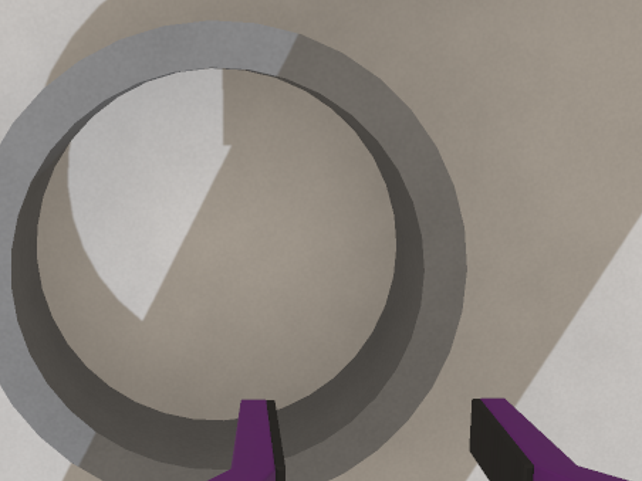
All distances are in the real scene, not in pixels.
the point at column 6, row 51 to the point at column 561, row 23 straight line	11.2 cm
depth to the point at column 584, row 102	18.3 cm
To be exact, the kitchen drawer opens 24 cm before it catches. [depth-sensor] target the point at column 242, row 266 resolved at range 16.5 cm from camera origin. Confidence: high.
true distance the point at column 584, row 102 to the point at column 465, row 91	2.3 cm
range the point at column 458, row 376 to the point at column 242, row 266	4.9 cm
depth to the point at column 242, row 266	16.5 cm
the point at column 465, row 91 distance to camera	16.4 cm
